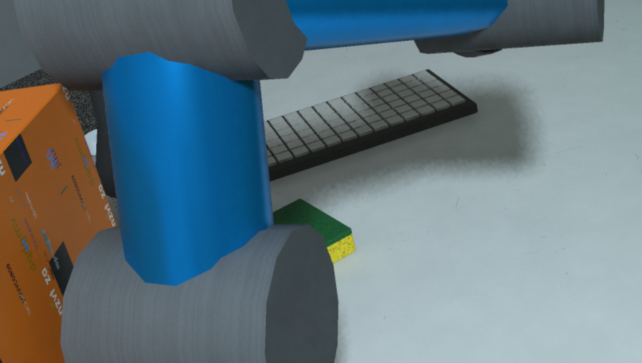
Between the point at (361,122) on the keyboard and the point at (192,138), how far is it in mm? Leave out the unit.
647

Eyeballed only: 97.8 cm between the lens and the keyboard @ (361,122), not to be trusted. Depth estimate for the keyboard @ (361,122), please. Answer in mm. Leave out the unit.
1028

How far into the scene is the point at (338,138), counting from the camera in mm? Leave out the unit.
1003

